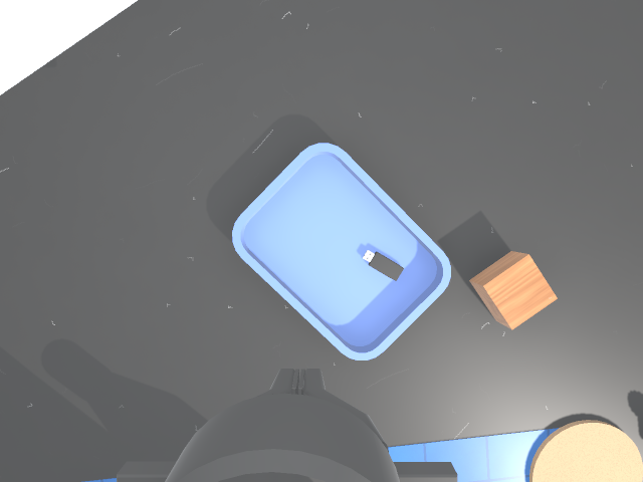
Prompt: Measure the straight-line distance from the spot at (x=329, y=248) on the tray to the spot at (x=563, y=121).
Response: 22.1 centimeters

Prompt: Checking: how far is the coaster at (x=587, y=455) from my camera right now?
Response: 29.6 centimeters

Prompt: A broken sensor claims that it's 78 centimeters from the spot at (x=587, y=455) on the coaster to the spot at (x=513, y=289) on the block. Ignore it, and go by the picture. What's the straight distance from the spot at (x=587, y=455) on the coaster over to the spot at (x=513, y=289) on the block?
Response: 17.7 centimeters

